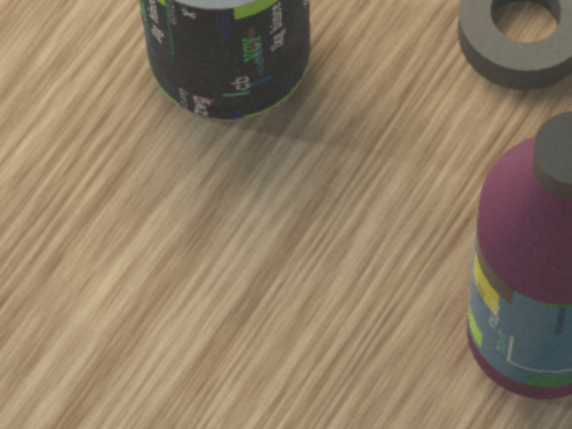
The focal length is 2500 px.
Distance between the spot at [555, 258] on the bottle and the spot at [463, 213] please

6.3 in

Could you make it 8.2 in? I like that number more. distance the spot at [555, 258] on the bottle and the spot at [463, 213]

6.3 in

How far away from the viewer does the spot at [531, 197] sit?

36.9 in

